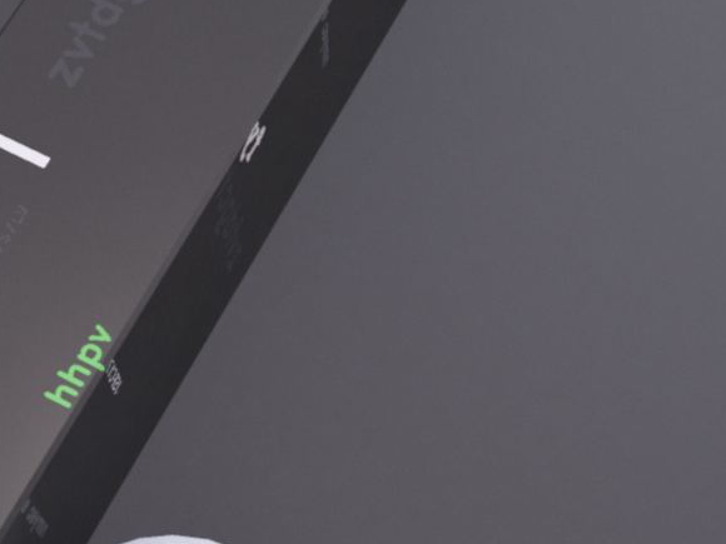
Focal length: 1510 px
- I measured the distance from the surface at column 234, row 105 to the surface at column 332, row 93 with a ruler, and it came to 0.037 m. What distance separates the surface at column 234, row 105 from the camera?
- Roughly 0.22 m.
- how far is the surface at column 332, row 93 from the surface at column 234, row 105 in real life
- 0.037 m.
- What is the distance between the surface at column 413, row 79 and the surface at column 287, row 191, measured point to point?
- Roughly 0.034 m.
